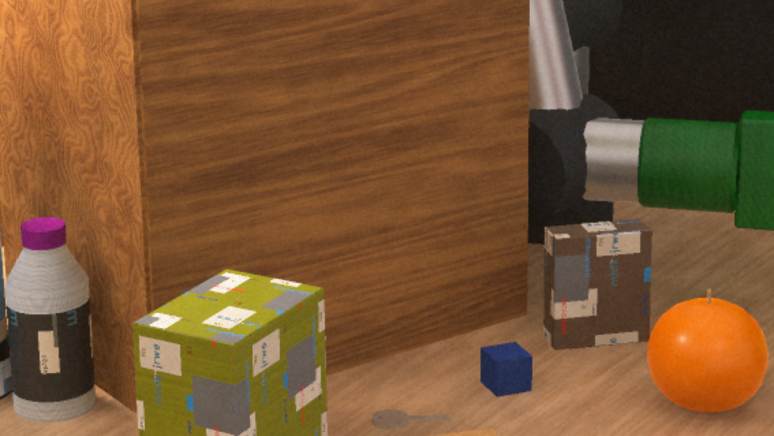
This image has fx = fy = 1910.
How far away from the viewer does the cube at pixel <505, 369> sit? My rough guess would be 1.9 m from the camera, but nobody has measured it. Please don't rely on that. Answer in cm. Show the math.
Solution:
Real size ~ 3.6 cm
Edges: (481, 369), (531, 369)
Size in the image = 531 - 481 = 50 px
Depth = focal length * real size / size in the image = 1910 * 3.6 / 50 = 137.5 cm
